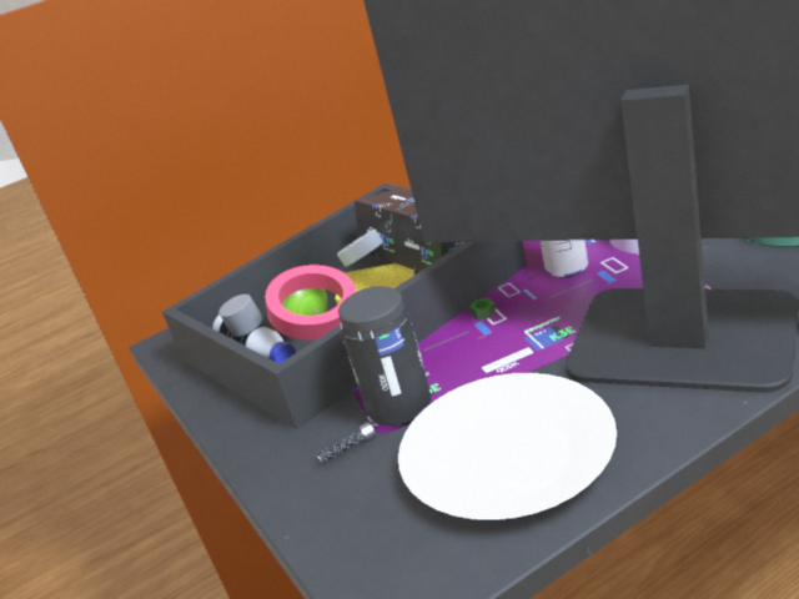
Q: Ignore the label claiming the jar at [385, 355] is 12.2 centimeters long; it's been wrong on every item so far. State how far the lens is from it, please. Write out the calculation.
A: Actual size ≈ 14.6 cm
Edges: (364, 288), (405, 423)
Size in the image = √((405 − 364)² + (423 − 288)²) = 141 px
Focal length ≈ 900 px
Depth = focal length × actual size ÷ size in the image = 900 × 14.6 ÷ 141 = 93.2 cm
